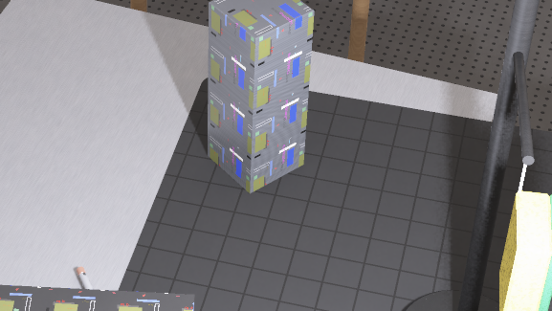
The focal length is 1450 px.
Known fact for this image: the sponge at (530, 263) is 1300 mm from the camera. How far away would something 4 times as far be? 5200 mm
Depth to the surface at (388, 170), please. About 1995 mm
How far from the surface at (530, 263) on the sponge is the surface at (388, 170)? About 702 mm
